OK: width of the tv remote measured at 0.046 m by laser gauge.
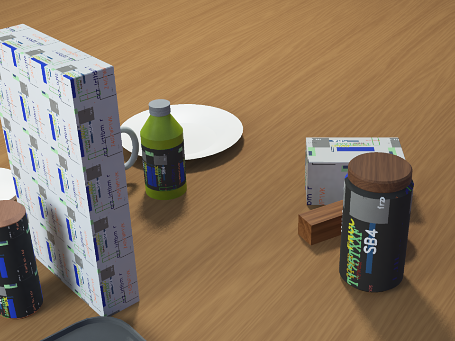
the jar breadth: 0.074 m
